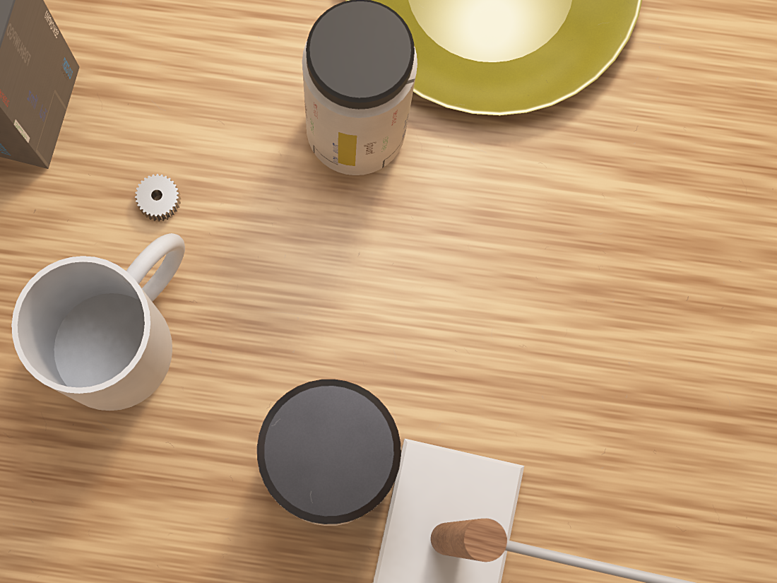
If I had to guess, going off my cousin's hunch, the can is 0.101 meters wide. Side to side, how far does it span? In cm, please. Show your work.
Distance: about 69.2 cm
Endpoints: (273, 407), (385, 496)
Apparent size = sqrt((385 - 273)^2 + (496 - 407)^2) = 143 px
Focal length: about 1360 px
True size = distance * apparent size / focal length = 69.2 * 143 / 1360 = 7.3 cm
